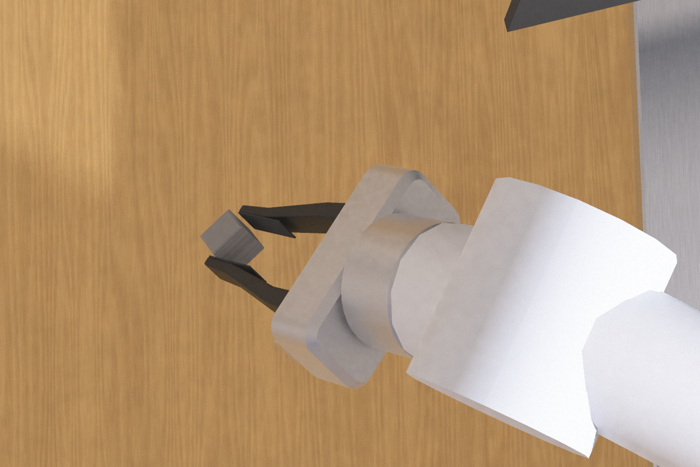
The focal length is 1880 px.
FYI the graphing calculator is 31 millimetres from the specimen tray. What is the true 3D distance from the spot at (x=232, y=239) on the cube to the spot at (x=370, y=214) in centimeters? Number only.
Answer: 12.5
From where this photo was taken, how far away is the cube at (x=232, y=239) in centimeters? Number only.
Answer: 110
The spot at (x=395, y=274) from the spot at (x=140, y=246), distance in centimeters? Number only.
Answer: 98.2
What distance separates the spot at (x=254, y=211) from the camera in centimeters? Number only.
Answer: 110.5
